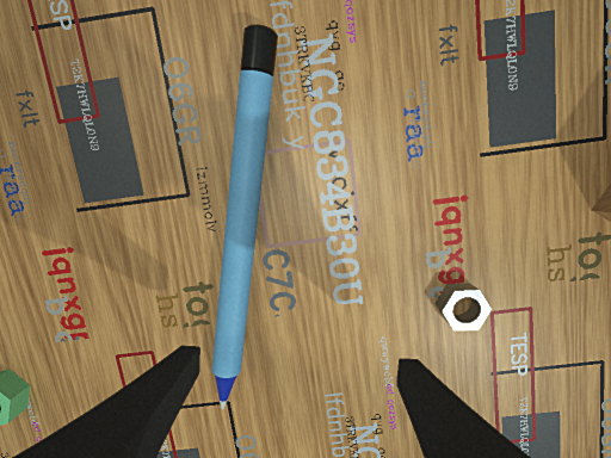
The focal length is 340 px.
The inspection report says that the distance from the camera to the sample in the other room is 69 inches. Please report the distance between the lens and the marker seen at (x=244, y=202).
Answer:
4.8 inches.
